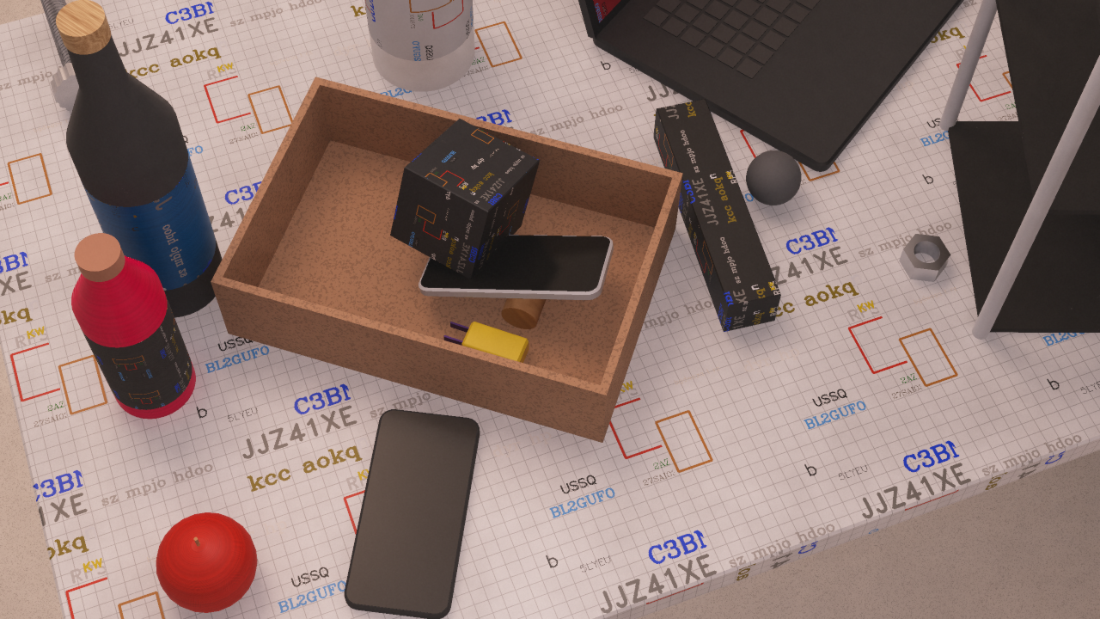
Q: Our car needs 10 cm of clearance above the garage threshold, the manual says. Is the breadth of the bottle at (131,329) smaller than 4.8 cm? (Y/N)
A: N
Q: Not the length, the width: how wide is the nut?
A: about 3.3 cm
